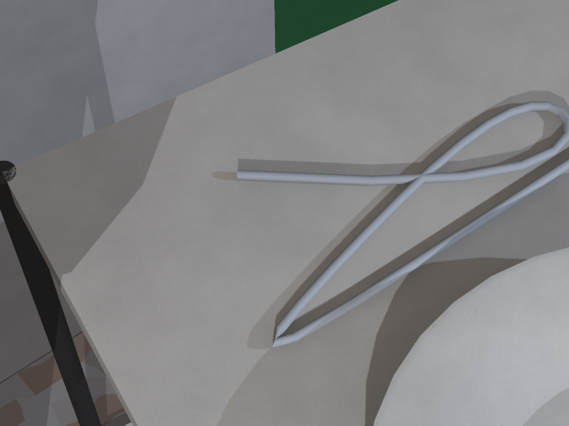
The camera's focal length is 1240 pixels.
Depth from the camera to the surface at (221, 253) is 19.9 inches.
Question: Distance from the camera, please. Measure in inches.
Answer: 19.9

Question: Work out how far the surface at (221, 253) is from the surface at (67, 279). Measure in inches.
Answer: 2.5

